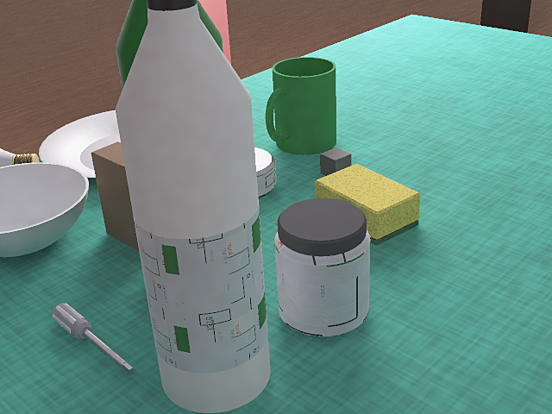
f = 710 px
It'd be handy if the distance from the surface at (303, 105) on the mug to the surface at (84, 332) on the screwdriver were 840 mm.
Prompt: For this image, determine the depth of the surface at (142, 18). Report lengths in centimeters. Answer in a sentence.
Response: Seen from the camera, the surface at (142, 18) lies at a depth of 55.4 centimeters.

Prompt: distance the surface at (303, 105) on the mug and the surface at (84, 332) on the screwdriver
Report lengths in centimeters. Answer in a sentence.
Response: Measured point to point, the surface at (303, 105) on the mug and the surface at (84, 332) on the screwdriver are 41.9 centimeters apart.

